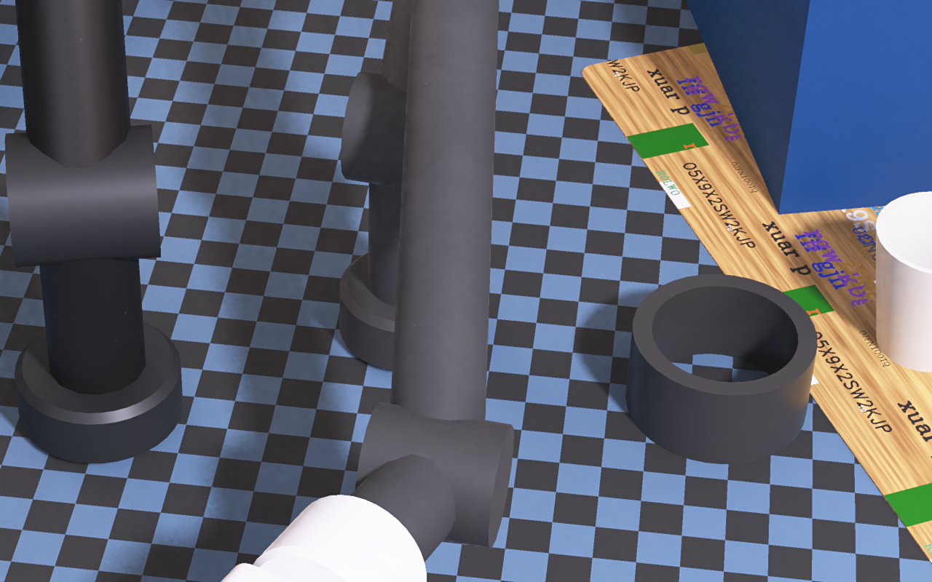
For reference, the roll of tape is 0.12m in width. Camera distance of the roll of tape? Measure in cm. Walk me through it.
True size = 12.0 cm, as given
Endpoints: (629, 359), (811, 378)
Size in pixels = sqrt((811 - 629)^2 + (378 - 359)^2) = 183 px
Focal length ≈ 2460 px
Distance = focal length * true size / size in pixels = 2460 * 12.0 / 183 = 161.3 cm
